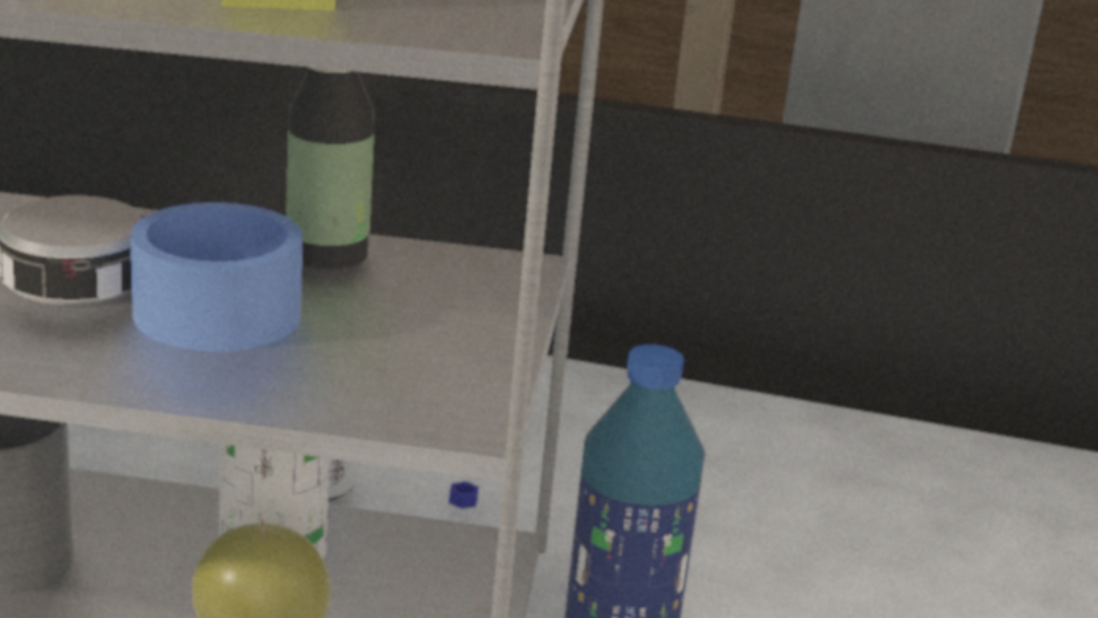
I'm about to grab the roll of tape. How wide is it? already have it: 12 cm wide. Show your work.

True span = 12.0 cm (given)
So the width is 12.0 cm.
